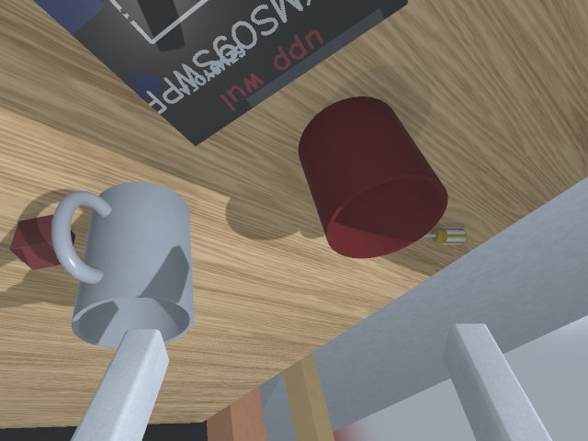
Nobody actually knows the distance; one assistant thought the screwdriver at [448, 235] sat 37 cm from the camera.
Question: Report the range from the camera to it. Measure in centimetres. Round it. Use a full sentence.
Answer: The camera is separated from the screwdriver at [448, 235] by 42 cm.

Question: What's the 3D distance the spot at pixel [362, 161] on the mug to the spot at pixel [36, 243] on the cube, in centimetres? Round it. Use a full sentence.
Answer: A string stretched from the spot at pixel [362, 161] on the mug to the spot at pixel [36, 243] on the cube would measure 25 cm.

